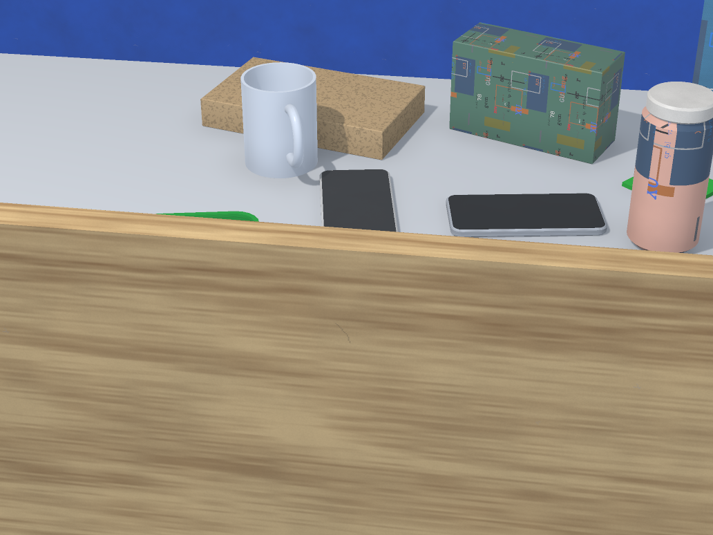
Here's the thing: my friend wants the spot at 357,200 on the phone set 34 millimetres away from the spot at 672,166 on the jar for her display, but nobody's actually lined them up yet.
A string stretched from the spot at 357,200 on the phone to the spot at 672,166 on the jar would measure 305 millimetres.
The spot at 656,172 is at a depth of 1139 millimetres.
